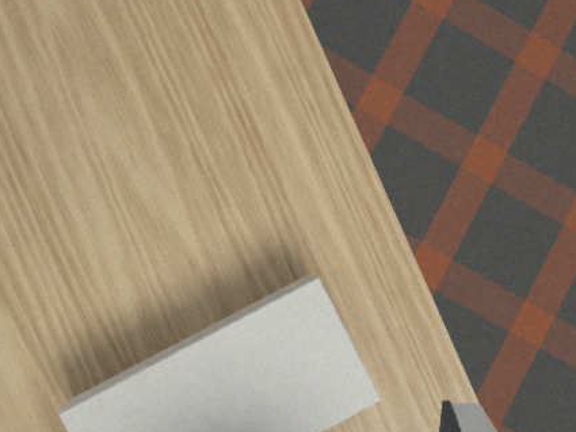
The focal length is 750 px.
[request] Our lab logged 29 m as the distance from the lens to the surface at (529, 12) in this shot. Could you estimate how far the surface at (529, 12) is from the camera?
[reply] It looks closer to 29 centimeters, so I'd double-check that 29 m.
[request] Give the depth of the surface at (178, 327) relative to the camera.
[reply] 26 centimeters
